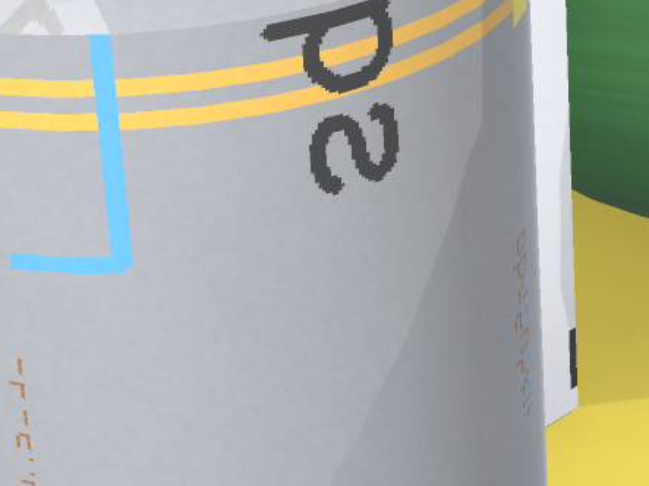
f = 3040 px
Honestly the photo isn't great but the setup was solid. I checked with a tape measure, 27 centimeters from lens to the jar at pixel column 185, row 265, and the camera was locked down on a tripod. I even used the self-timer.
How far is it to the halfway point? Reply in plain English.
That comes to 13.5 centimeters.
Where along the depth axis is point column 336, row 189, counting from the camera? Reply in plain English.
27.1 centimeters.
